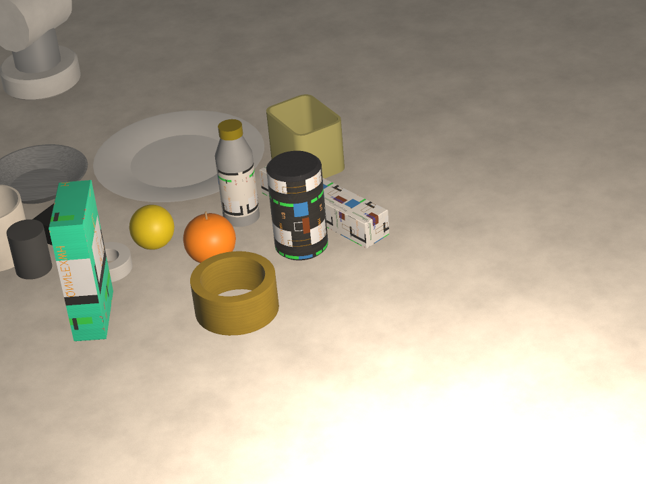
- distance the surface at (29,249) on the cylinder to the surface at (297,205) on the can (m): 0.34
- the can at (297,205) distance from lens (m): 1.69
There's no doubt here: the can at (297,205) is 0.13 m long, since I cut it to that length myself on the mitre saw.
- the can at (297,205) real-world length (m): 0.13
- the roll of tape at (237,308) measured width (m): 0.09
